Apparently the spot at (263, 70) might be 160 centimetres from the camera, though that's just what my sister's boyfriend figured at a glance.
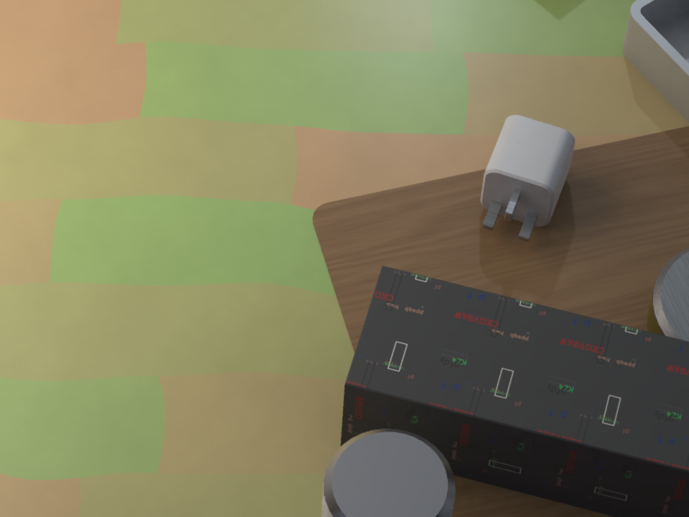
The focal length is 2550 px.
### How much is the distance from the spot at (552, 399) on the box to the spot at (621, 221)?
18 centimetres.

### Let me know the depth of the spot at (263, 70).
156 centimetres.

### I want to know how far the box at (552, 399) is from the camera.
136 centimetres.

